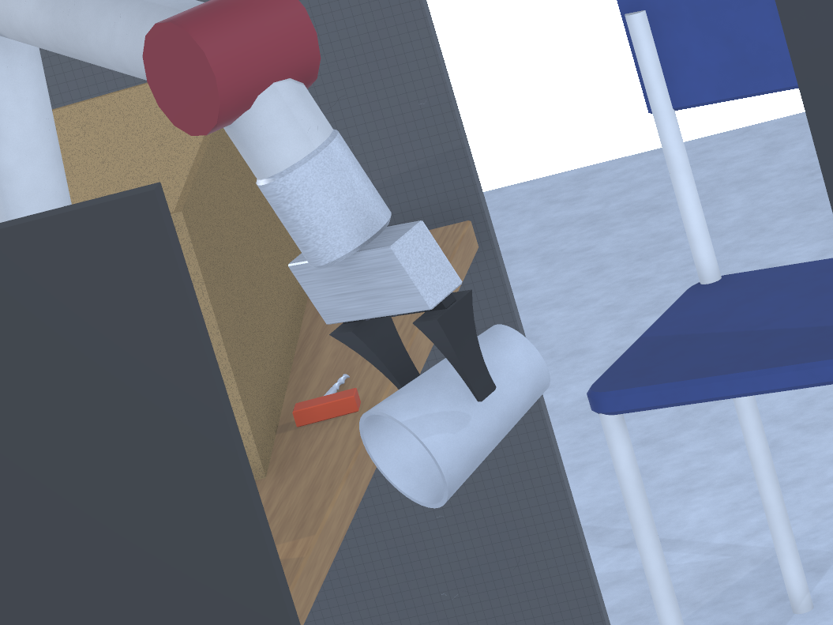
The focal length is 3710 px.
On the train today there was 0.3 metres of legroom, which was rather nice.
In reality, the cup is 0.06 metres wide.
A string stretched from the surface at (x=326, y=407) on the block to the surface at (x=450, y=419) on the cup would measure 0.73 metres.
